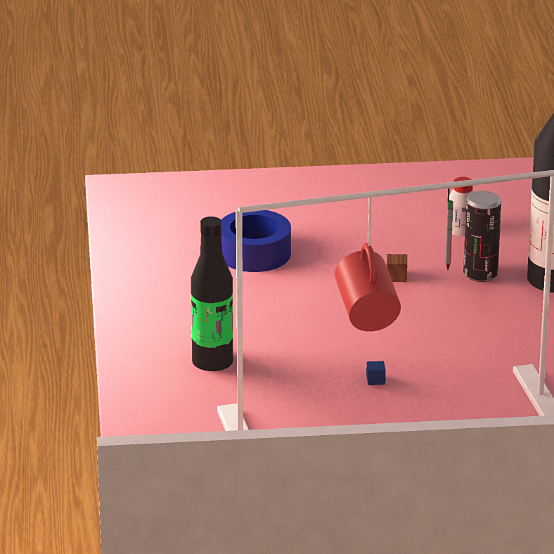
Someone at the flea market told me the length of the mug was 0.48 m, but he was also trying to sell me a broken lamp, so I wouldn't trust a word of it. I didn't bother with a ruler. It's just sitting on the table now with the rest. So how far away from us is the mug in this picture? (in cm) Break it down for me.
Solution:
Actual size ≈ 11.2 cm
Edges: (353, 252), (381, 329)
Size in pixels = √((381 - 353)² + (329 - 252)²) = 82 px
Focal length ≈ 2800 px
Depth = focal length · actual size / size in pixels = 2800 · 11.2 / 82 = 382.4 cm
